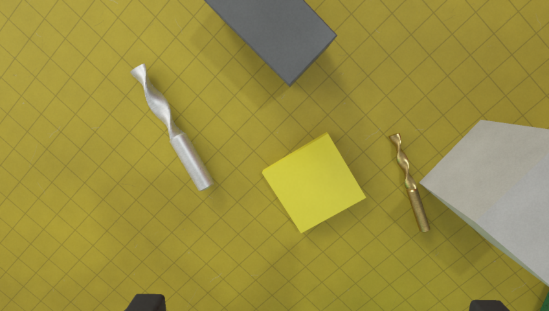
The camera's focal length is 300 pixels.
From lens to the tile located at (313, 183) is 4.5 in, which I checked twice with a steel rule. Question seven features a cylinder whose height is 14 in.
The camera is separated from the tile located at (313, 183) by 4.5 in.
